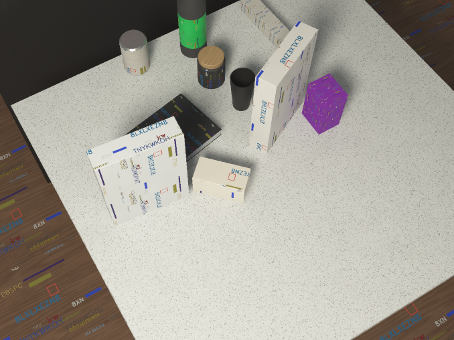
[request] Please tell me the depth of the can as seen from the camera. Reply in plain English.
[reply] The range from the camera to the can is 5.2 ft.
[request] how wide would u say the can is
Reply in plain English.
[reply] The true width of the can is 0.2 ft.
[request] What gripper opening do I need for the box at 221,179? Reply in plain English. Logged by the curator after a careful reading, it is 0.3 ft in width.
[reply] The physical width of the box at 221,179 comes out to 0.3 ft.
